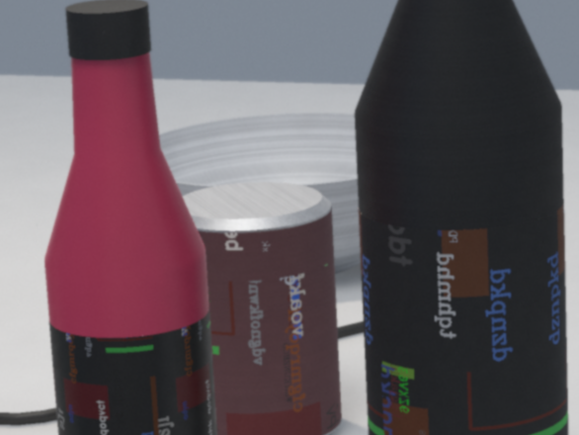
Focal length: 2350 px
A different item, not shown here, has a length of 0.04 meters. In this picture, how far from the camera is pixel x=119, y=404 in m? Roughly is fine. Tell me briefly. Close to 0.85 meters.
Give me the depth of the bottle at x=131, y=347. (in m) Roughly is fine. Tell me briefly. Somewhere near 0.85 meters.
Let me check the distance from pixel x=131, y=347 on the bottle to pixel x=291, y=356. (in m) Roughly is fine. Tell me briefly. My estimate is 0.2 meters.
